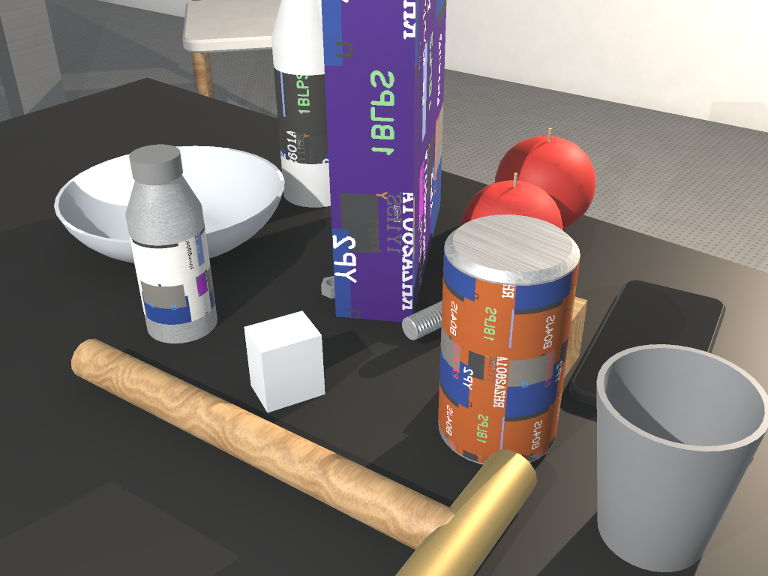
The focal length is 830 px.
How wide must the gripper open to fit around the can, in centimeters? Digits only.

6.3

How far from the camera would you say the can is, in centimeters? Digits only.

39.7

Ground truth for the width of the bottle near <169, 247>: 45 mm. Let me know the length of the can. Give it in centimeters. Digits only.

12

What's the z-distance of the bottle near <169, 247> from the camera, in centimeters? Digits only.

50.4

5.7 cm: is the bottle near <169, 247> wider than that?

no

